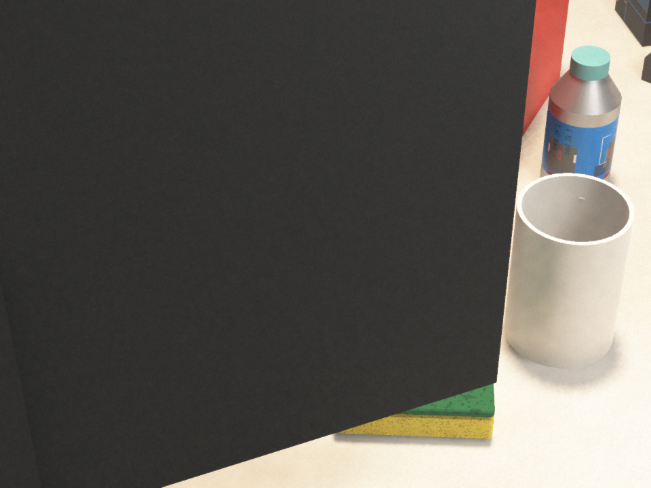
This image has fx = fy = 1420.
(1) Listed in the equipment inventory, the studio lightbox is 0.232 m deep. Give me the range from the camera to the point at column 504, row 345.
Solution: 1.009 m
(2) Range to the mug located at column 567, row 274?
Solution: 0.936 m
